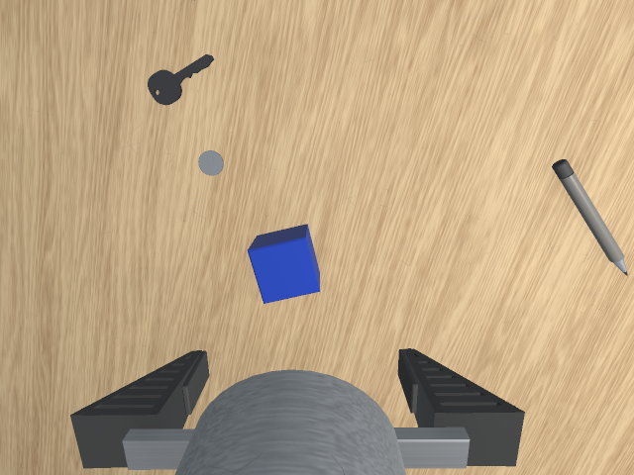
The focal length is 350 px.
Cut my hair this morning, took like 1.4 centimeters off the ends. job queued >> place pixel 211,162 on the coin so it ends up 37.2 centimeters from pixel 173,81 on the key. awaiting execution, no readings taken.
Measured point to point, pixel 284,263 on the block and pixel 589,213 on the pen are 24.9 centimeters apart.
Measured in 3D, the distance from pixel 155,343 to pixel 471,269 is 29.8 centimeters.
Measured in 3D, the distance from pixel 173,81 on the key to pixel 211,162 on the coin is 6.5 centimeters.
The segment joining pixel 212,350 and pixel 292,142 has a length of 20.7 centimeters.
